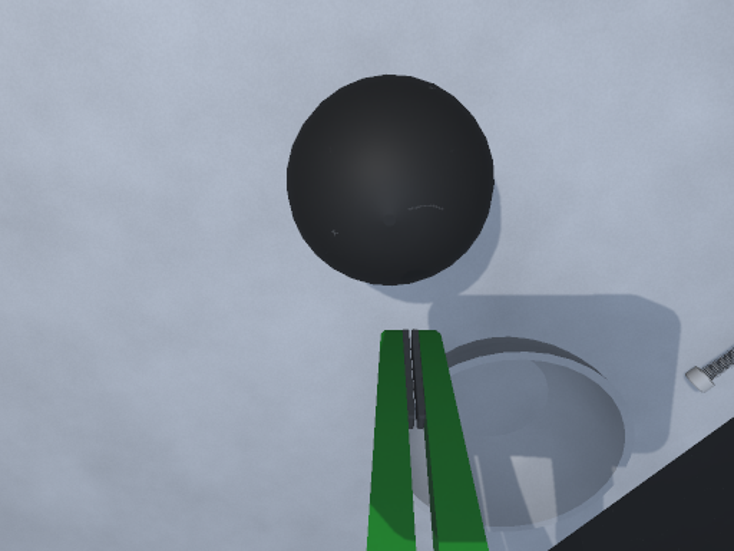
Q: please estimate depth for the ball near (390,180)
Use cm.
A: 11.3 cm or so.
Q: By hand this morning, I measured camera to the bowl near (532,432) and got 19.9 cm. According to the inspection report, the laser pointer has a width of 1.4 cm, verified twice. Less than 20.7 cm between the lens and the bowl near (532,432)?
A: Yes.
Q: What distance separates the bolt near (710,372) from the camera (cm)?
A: It's 18.3 cm away.
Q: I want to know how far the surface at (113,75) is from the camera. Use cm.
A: 15.1 cm from the camera.
